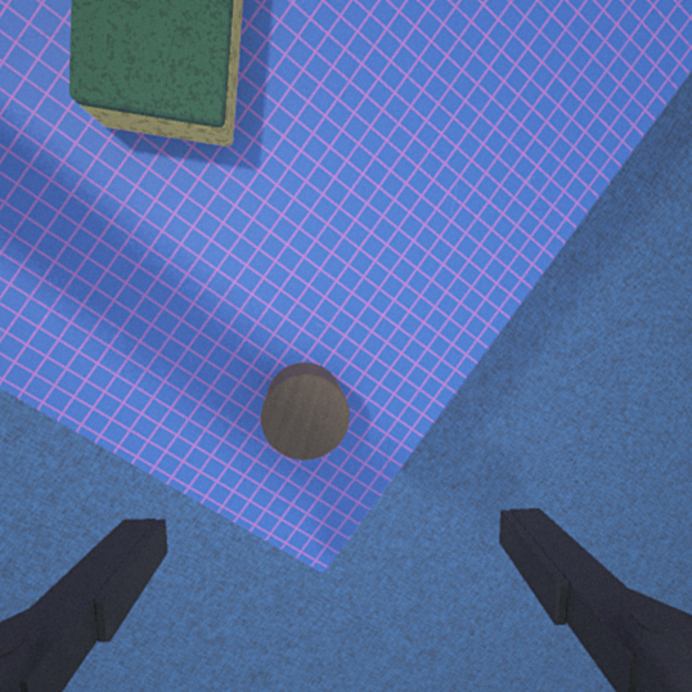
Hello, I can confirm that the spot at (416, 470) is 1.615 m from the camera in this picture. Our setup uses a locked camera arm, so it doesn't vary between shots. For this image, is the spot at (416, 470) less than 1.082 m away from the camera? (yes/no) No
